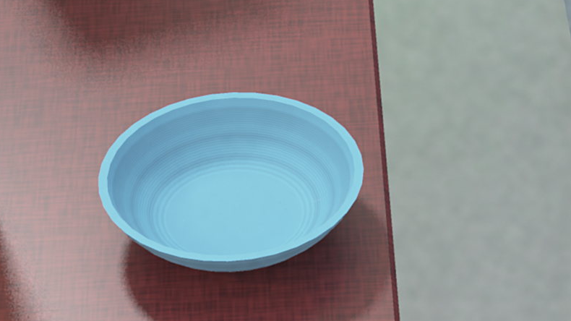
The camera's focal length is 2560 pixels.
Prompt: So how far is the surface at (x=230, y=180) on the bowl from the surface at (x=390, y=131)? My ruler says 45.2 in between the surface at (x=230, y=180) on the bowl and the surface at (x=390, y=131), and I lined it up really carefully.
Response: 45.2 in

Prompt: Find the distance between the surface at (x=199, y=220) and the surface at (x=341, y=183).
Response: 2 in

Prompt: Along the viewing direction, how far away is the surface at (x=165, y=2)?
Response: 39.9 in

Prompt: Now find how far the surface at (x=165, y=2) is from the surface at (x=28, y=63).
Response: 2.5 in

